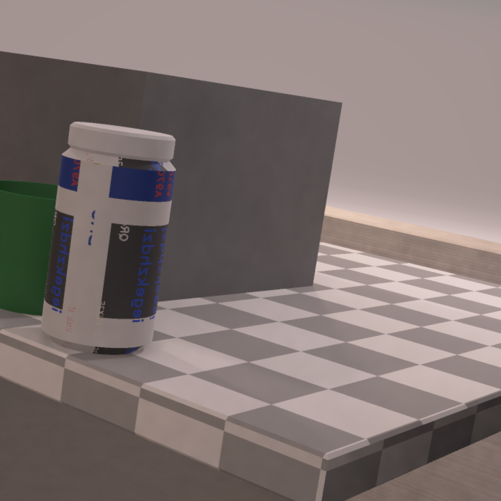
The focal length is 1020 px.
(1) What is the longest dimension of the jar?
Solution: approximately 5.3 inches
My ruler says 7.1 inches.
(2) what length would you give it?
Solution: 7.1 inches
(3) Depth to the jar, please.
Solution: approximately 31.4 inches
